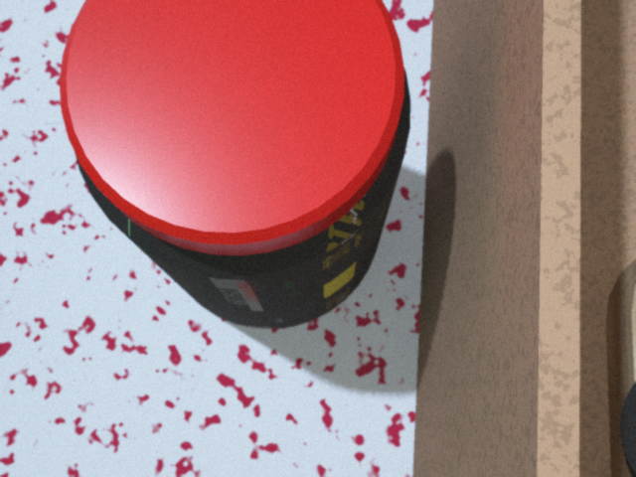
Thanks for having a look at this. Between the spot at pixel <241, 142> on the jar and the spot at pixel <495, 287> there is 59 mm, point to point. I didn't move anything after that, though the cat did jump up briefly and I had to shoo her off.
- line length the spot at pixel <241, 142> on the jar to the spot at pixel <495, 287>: 59 mm
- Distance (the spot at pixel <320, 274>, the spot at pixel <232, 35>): 67 mm
